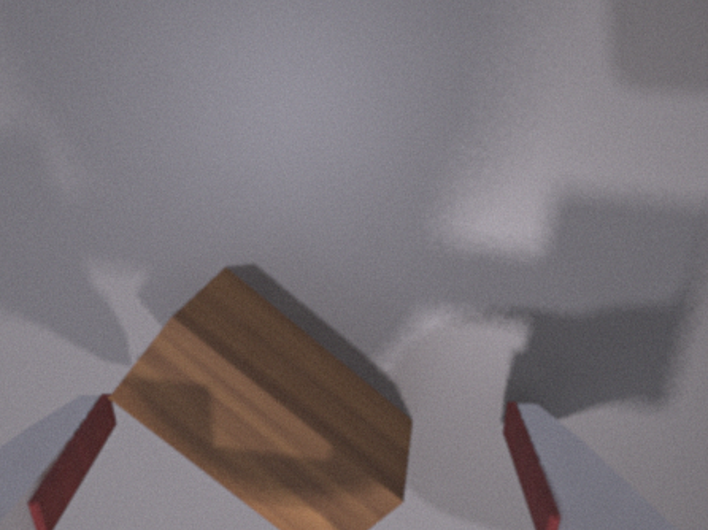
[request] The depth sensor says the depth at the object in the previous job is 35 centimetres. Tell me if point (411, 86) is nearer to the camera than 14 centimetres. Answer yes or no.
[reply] Yes.
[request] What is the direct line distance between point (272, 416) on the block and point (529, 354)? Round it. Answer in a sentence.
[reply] Measured in 3D, the distance from point (272, 416) on the block to point (529, 354) is 6 centimetres.
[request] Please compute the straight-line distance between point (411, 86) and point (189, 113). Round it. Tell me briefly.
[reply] As the crow flies, point (411, 86) to point (189, 113) is 5 centimetres.
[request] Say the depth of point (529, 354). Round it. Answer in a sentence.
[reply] Seen from the camera, point (529, 354) lies at a depth of 13 centimetres.
